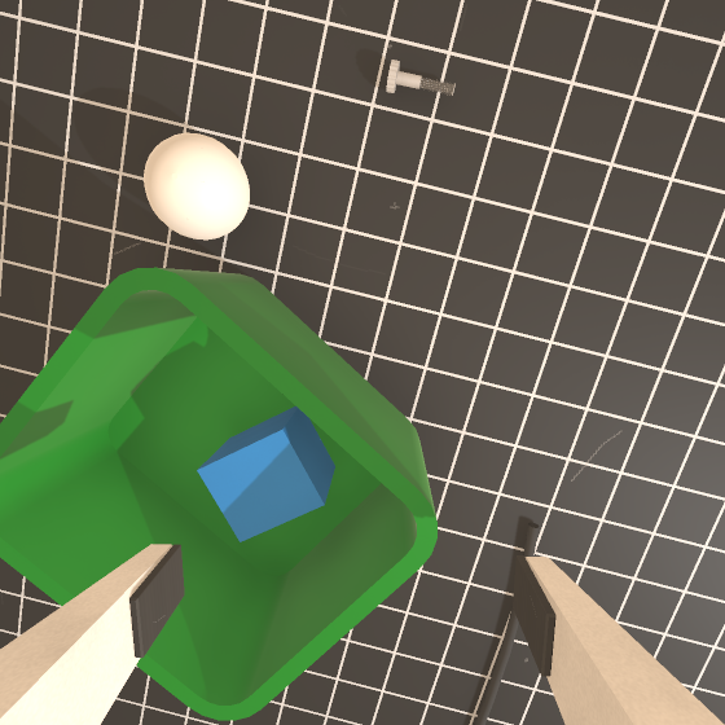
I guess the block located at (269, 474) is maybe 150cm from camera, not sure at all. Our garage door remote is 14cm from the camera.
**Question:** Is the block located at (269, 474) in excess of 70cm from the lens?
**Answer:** no

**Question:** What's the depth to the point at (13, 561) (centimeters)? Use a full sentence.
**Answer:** The depth at the point at (13, 561) is 16cm.

